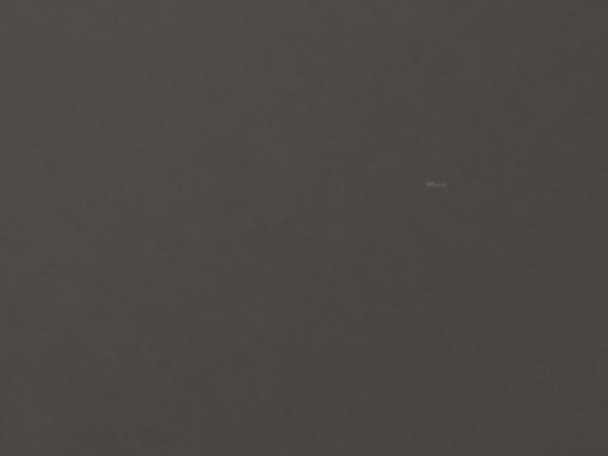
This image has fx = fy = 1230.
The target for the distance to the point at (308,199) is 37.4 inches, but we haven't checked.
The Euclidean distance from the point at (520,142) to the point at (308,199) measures 1.8 inches.
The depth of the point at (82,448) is 9.6 inches.
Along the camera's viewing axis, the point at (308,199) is 9.6 inches out.
